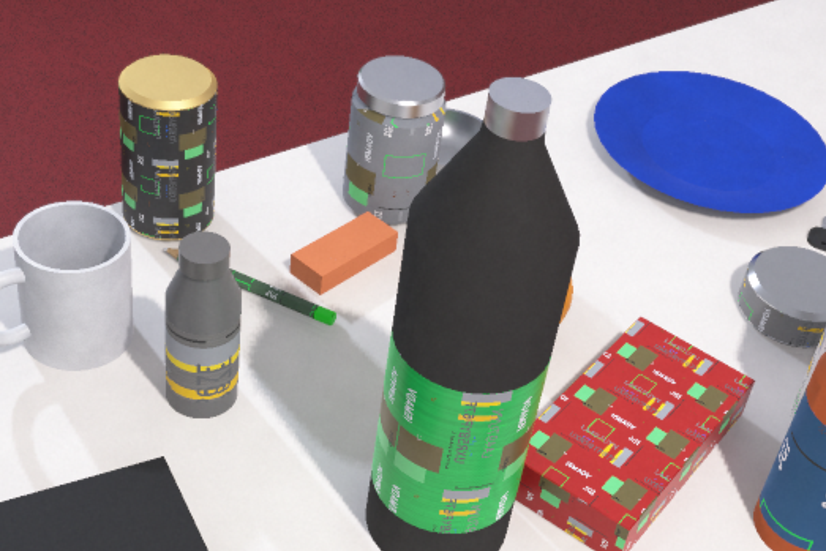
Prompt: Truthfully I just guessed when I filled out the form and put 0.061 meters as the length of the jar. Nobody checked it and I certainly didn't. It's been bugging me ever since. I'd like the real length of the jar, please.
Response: 0.123 meters

